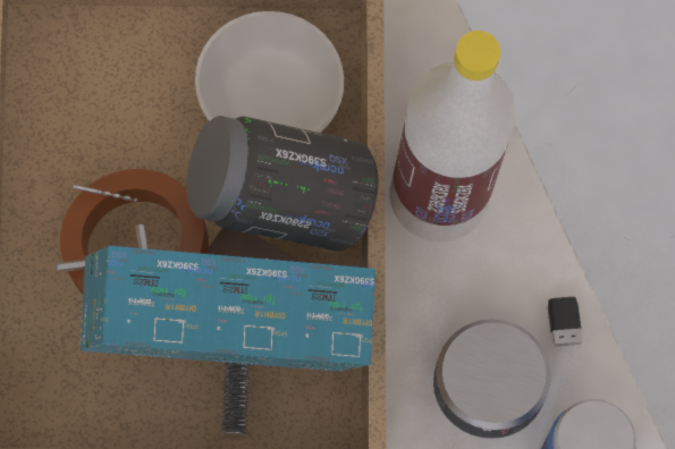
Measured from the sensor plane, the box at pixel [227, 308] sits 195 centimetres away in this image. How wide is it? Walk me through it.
Depth = 195.0 cm (from the question)
Edges: (224, 361), (232, 257)
Apparent size = sqrt((232 - 224)**2 + (361 - 257)**2) = 104 px
Focal length ~ 3090 px
Real size = depth * apparent size / focal length = 195.0 * 104 / 3090 = 6.6 cm
